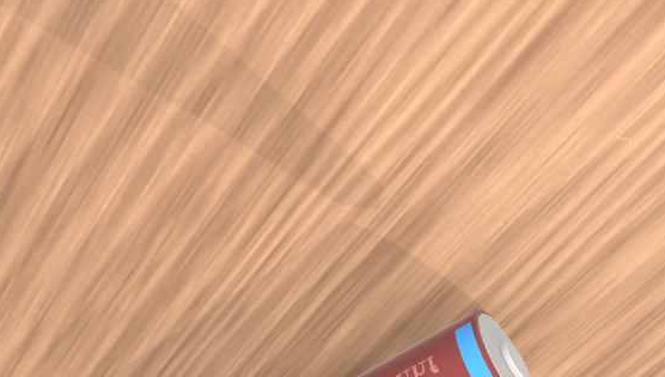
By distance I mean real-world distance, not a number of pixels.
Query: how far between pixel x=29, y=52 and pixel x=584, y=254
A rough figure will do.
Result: Around 9 centimetres.
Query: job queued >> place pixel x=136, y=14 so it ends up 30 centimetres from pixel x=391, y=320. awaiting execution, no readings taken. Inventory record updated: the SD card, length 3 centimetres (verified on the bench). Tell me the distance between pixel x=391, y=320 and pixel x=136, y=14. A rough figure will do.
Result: About 7 centimetres apart.
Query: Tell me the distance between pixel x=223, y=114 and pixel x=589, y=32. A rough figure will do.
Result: About 5 centimetres apart.
